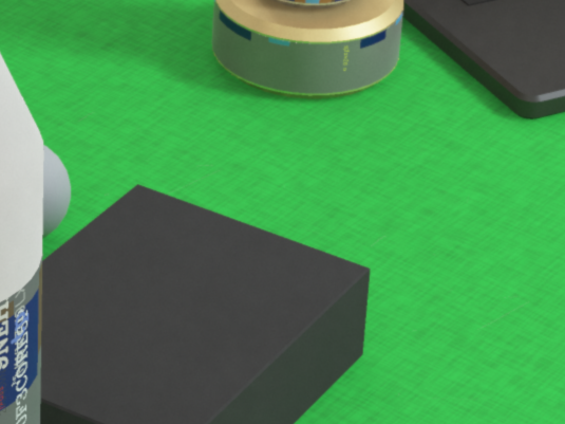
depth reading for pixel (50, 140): 1.19 meters
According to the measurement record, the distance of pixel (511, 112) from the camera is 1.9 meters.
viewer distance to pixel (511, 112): 1.9 meters
